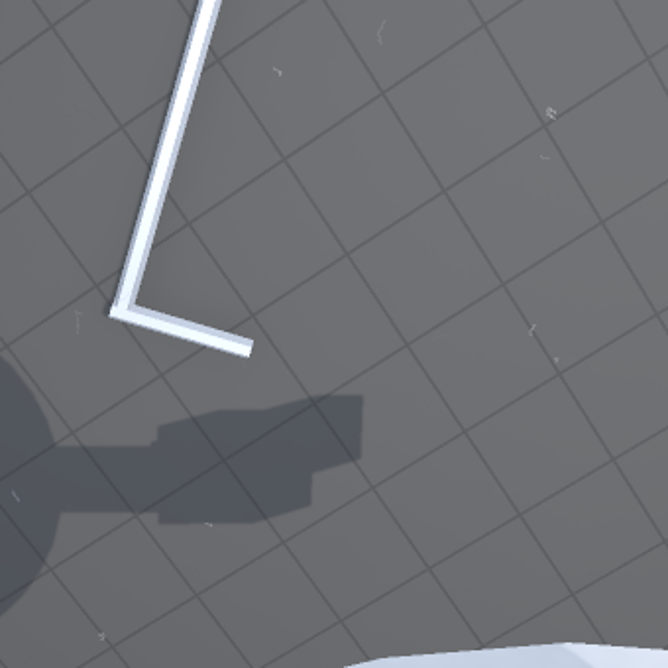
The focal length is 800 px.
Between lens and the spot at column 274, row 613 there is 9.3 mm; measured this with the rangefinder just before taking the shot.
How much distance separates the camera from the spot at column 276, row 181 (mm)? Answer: Roughly 159 mm
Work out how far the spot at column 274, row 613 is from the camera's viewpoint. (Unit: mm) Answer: About 187 mm, going by the photo. Is 9.3 mm a typo?
